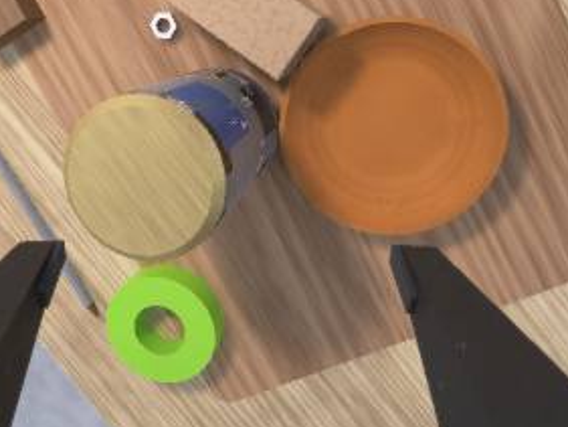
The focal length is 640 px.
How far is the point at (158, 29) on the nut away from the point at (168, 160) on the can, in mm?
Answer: approx. 133 millimetres
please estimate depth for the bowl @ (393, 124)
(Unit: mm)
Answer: approx. 330 millimetres
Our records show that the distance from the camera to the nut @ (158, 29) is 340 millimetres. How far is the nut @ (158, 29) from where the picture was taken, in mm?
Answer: 340 millimetres
